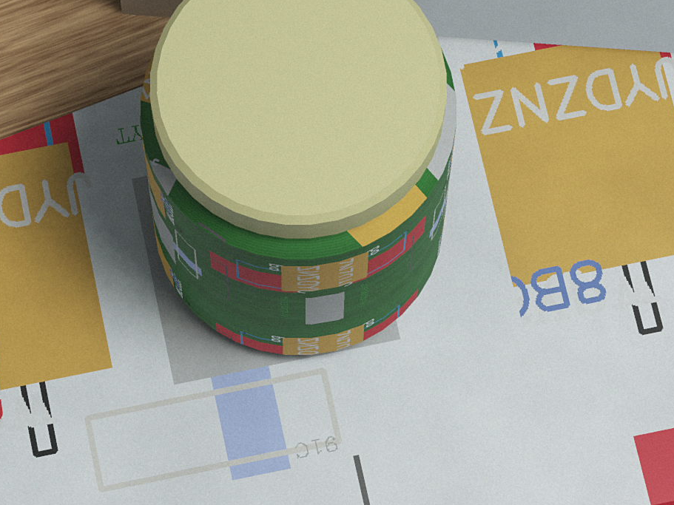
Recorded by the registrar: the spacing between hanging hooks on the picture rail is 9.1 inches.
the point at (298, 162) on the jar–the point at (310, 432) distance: 4.8 inches
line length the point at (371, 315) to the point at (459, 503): 2.5 inches
